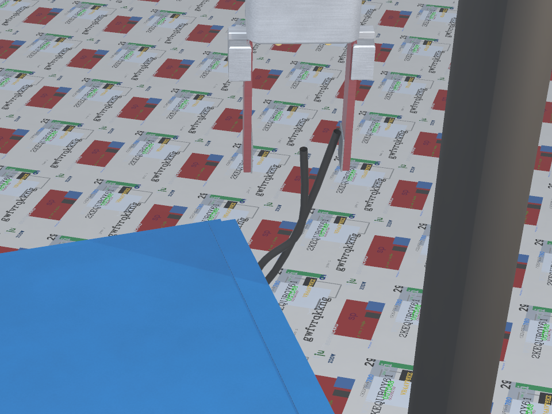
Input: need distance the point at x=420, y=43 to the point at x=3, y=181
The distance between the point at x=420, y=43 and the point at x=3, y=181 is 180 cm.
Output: 180 cm.
